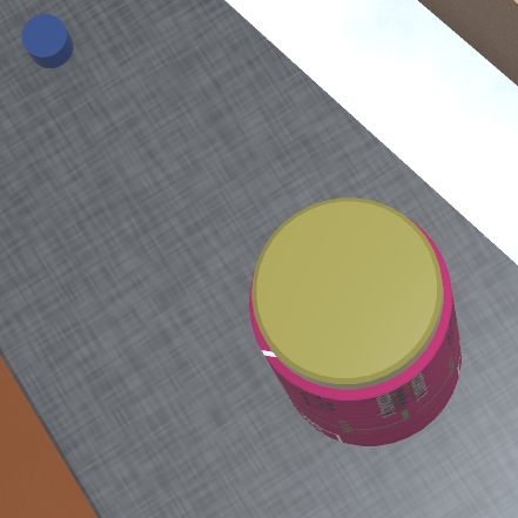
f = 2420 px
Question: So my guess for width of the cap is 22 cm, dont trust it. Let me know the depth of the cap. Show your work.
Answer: Physical size ≈ 2.1 cm
Endpoints: (28, 53), (66, 28)
Size in the image = √((66 - 28)² + (53 - 28)²) = 45 px
Depth = focal length · physical size / size in the image = 2420 · 2.1 / 45 = 112.9 cm
